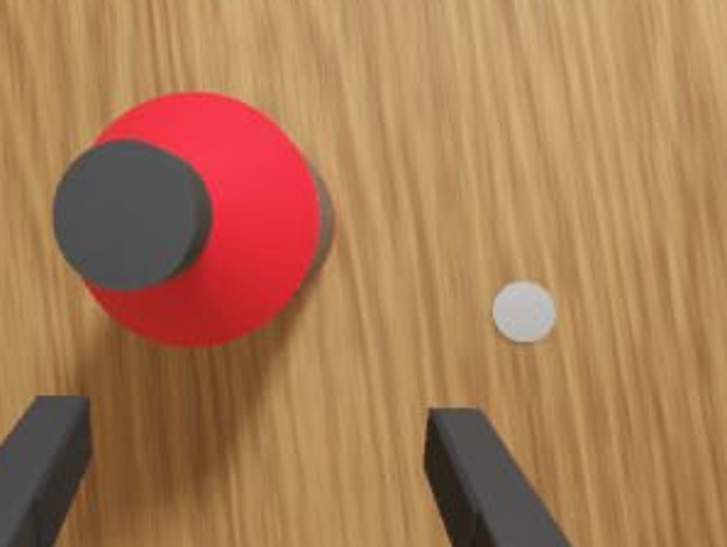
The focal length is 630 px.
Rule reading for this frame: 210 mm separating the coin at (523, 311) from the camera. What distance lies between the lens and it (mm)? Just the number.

210

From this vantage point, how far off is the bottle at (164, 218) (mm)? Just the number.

92

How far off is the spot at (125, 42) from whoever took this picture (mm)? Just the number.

205

